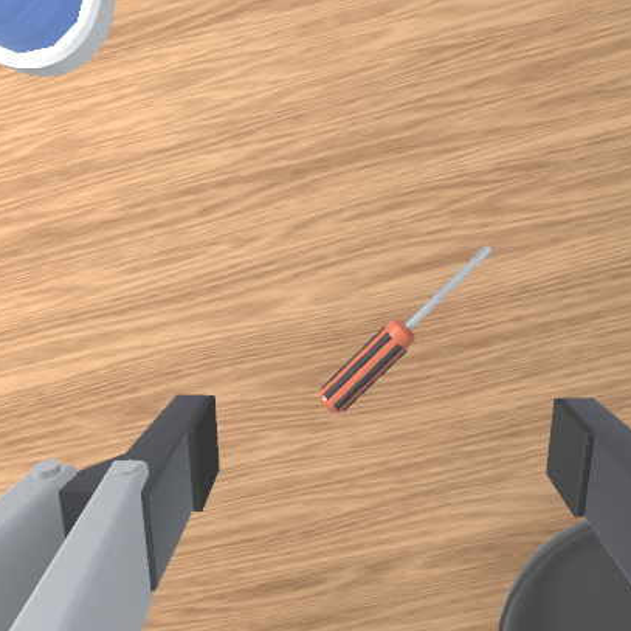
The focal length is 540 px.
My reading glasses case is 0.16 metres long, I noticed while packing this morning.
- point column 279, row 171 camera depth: 0.322 metres.
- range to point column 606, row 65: 0.299 metres.
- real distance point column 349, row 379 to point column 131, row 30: 0.24 metres.
